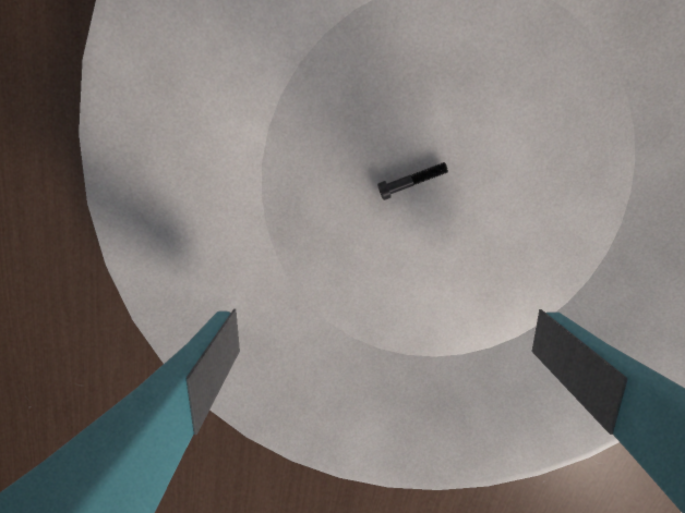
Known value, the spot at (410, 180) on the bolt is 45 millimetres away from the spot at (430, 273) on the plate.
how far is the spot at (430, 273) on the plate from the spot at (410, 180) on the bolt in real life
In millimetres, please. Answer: 45
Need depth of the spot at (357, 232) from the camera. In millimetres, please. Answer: 158
